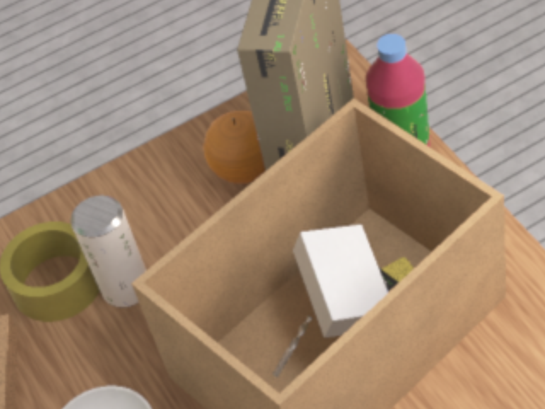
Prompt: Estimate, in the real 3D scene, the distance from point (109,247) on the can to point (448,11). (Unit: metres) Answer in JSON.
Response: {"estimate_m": 1.76}

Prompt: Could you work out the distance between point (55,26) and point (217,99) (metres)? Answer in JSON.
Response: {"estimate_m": 0.47}

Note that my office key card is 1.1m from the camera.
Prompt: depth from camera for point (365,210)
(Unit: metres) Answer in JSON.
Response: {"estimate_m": 1.48}

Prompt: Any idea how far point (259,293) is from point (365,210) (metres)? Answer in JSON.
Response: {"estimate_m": 0.16}

